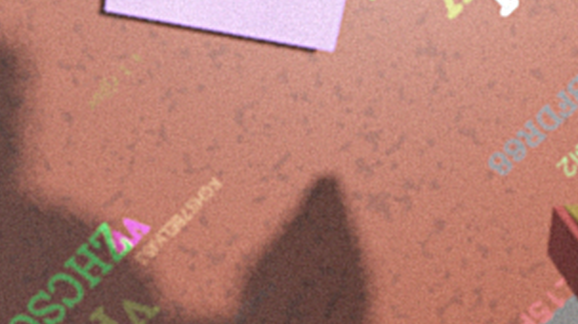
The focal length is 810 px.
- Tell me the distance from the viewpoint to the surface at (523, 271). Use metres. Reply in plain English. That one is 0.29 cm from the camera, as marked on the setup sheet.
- 0.29 cm can't be right. It looks like about 0.294 m.
